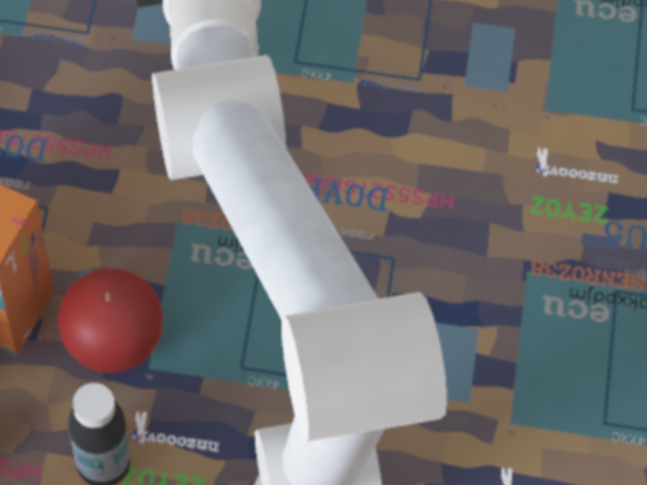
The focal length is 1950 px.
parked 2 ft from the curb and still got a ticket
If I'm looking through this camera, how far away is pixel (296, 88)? 5.6 ft
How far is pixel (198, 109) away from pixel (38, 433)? 1.2 ft
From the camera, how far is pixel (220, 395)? 5.1 ft
